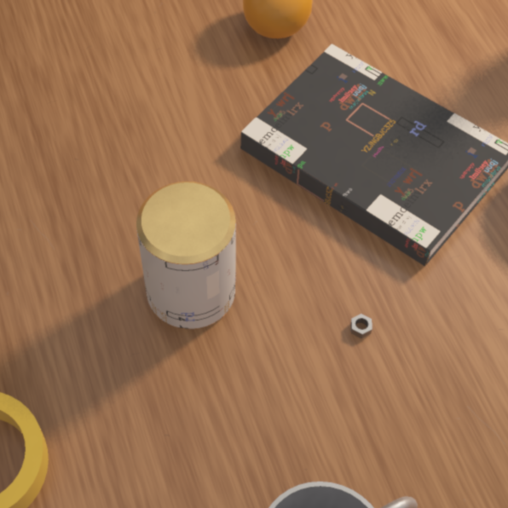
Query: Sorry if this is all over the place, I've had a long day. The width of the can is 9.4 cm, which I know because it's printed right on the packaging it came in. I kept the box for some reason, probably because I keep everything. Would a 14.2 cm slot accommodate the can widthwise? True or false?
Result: True
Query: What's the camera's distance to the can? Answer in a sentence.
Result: It's 93.7 cm away.
